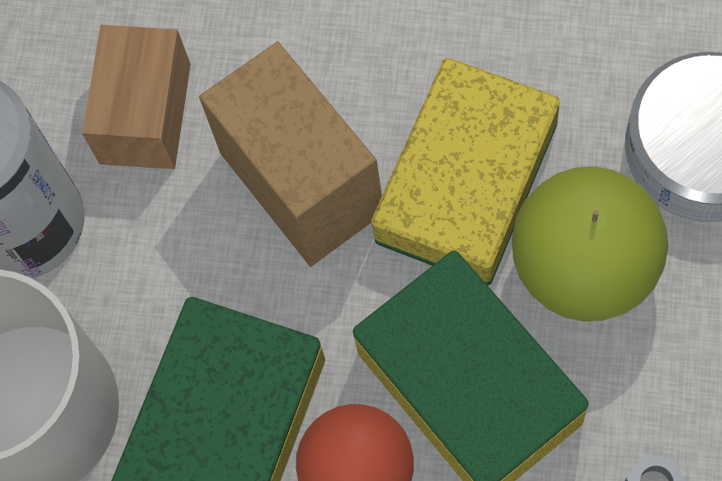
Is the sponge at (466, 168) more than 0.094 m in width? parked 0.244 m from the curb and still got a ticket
no
